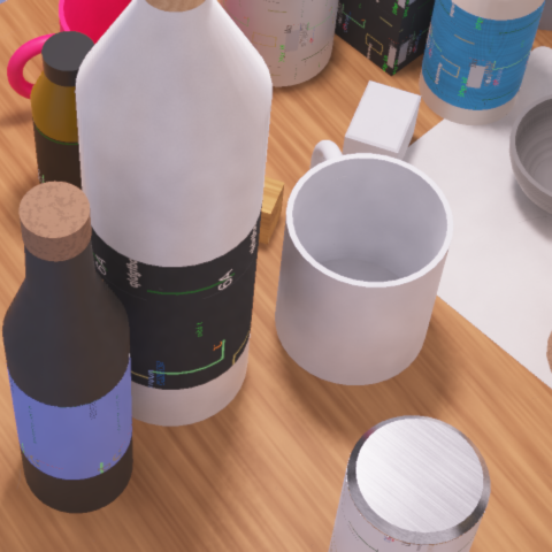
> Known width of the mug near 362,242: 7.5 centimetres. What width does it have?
7.5 centimetres
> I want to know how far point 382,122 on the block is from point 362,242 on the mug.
7.1 centimetres
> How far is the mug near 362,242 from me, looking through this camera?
78.5 centimetres
